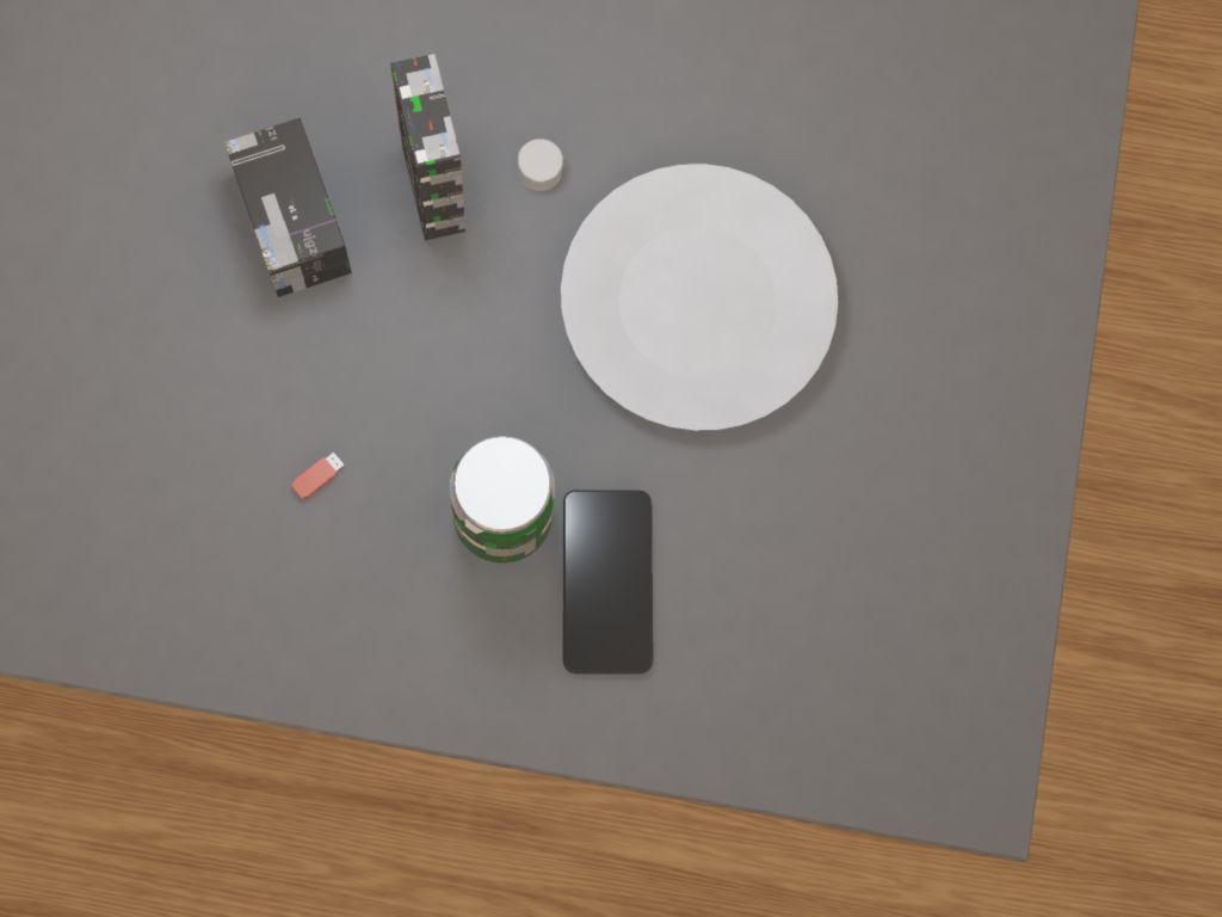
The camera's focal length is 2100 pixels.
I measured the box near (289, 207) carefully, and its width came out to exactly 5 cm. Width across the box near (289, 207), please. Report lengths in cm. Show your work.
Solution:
Actual span ≈ 5.0 cm (given)
Answer: 5.0 cm
